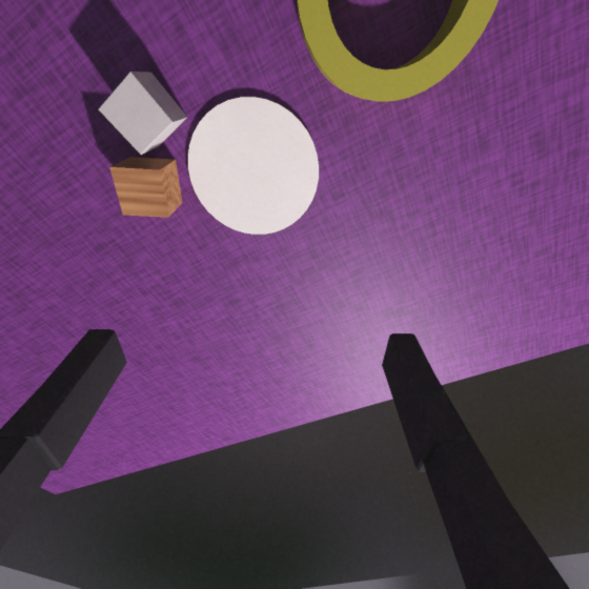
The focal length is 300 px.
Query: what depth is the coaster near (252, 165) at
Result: Roughly 226 millimeters.
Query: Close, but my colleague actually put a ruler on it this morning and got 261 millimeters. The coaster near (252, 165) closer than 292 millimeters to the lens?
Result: Yes
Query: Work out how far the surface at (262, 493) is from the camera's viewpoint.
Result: Depth: 2427 millimeters.
